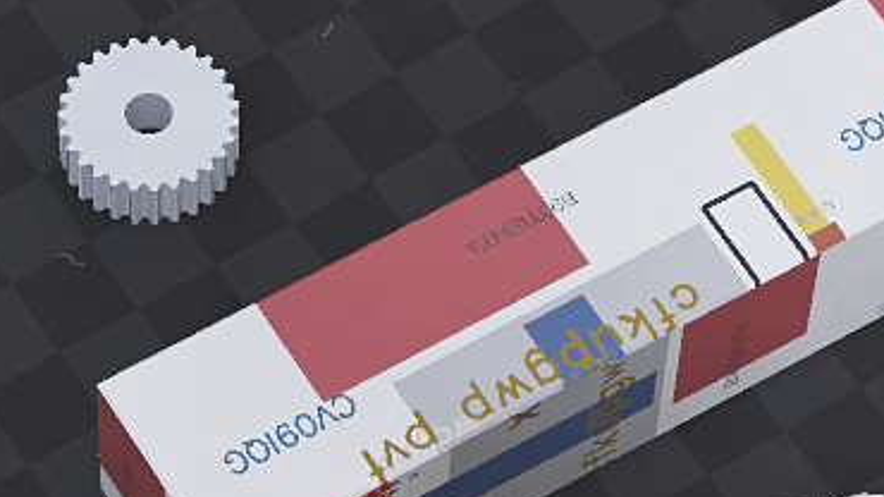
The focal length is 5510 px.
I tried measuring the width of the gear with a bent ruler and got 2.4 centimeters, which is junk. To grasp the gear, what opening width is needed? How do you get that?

Distance from the camera ~ 105.6 cm
Edges: (60, 131), (237, 131)
Size in the image = 237 - 60 = 177 px
Real size = distance from the camera * size in the image / focal length = 105.6 * 177 / 5510 = 3.4 cm
